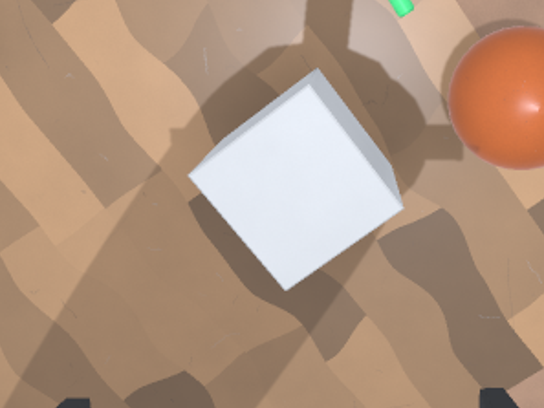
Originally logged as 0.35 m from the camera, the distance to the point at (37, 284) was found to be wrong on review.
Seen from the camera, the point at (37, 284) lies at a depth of 0.31 m.
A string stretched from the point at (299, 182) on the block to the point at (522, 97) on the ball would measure 0.08 m.
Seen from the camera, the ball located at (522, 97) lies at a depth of 0.2 m.
